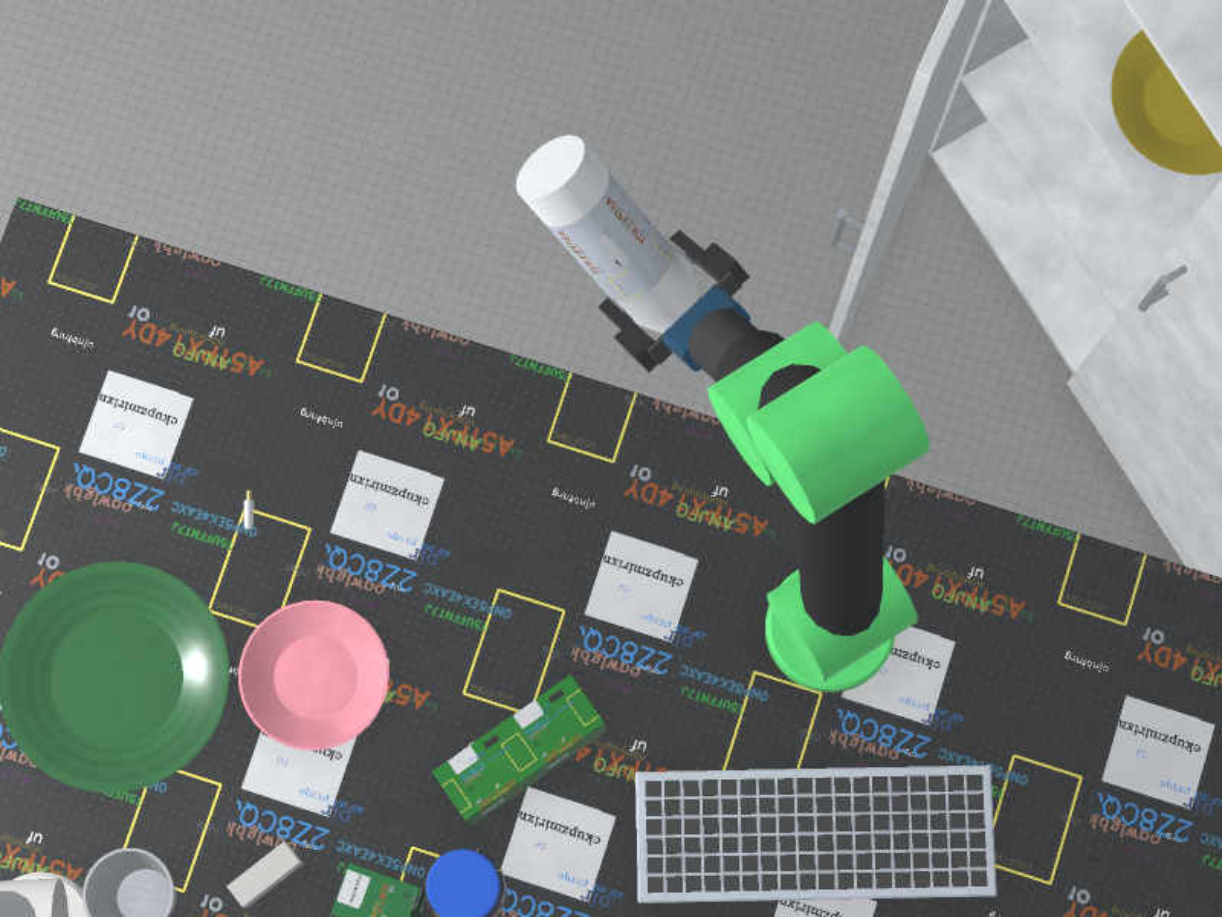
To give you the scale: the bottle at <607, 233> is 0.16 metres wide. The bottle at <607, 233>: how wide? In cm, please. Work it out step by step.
True size ≈ 16.0 cm (as stated)
So the width is 16.0 cm.
